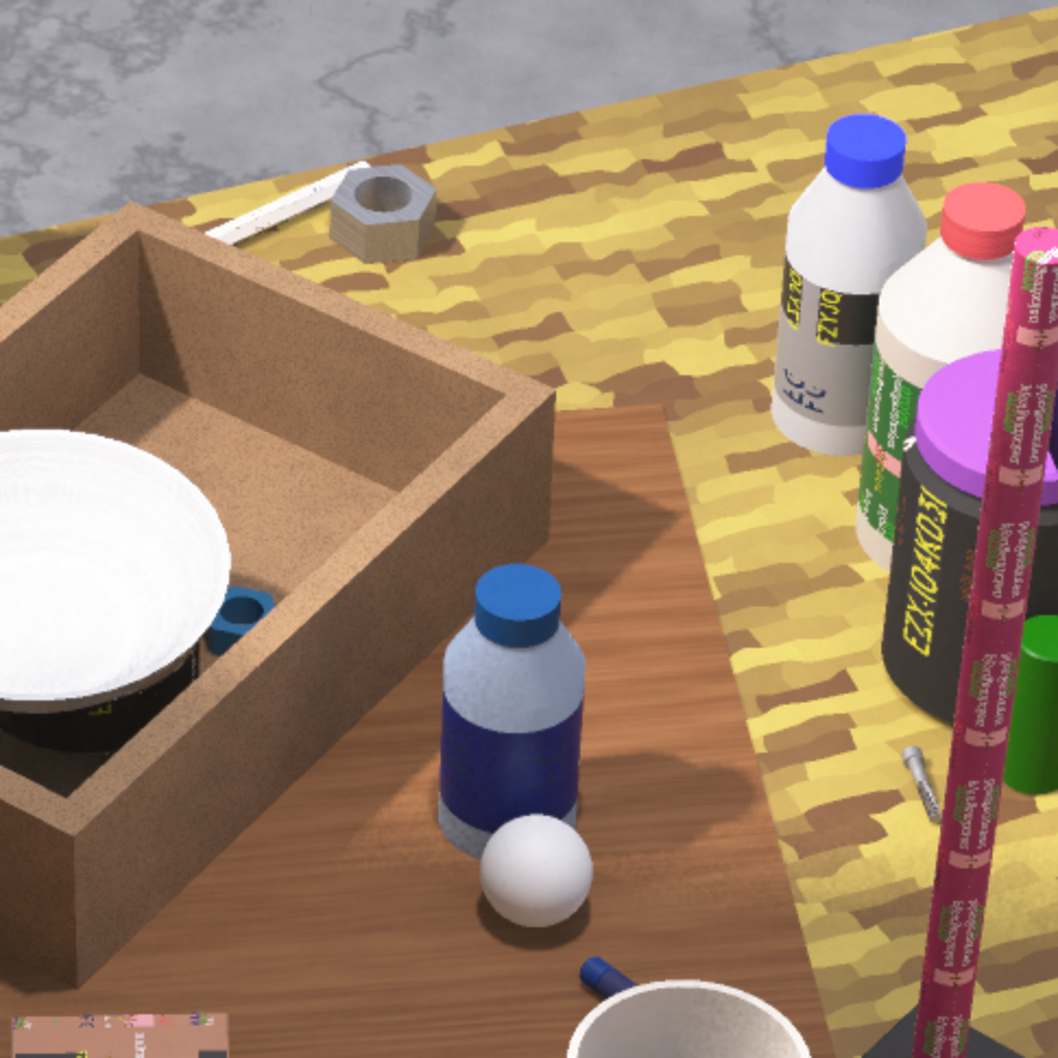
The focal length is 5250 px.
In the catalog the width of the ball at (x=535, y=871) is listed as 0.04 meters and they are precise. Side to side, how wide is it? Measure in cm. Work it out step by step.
Physical size = 4.0 cm (given)
No estimate is needed, so the answer is 4.0 cm.
